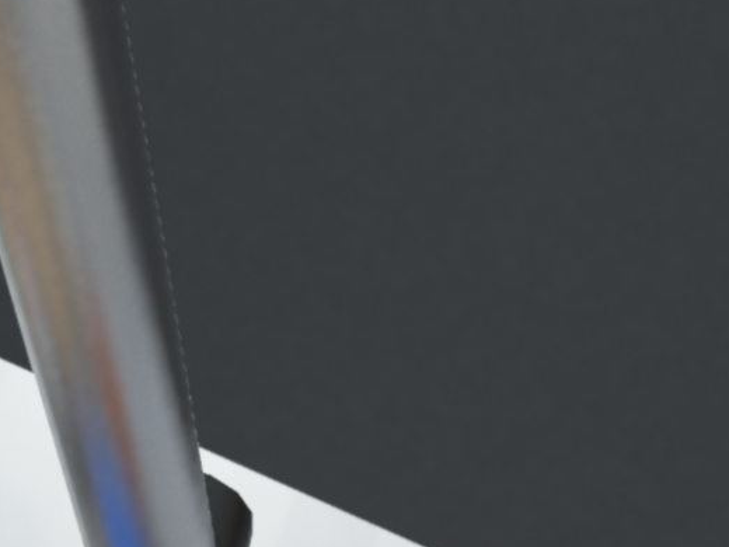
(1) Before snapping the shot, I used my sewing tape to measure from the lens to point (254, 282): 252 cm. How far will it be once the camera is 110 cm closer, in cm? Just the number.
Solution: 142
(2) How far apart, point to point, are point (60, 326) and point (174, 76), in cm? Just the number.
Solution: 272
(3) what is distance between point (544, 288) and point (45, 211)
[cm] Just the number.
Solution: 203
